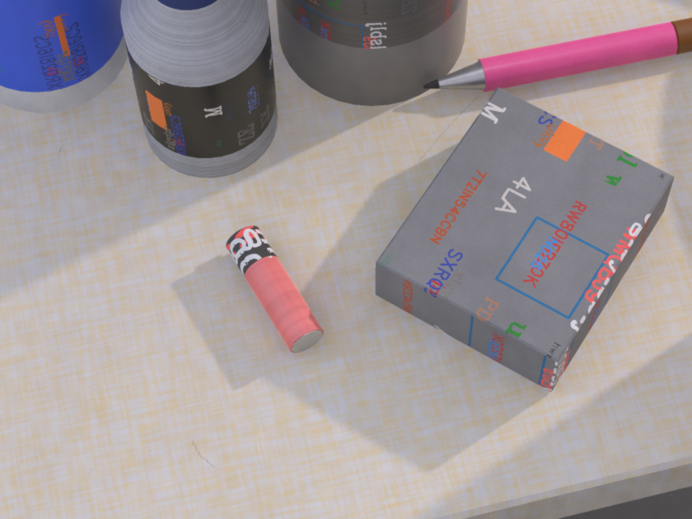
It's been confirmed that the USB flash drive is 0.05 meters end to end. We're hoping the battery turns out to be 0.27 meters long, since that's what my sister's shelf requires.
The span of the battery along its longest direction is 0.05 meters.
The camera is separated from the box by 0.64 meters.
